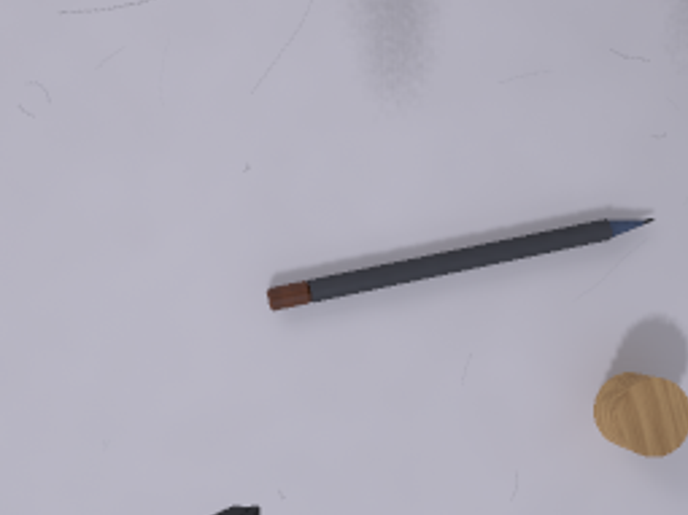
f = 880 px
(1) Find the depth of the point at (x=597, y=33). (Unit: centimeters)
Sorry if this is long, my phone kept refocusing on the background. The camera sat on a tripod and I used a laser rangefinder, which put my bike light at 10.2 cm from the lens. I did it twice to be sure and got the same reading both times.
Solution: 31.2
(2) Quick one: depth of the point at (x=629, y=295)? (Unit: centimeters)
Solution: 30.9
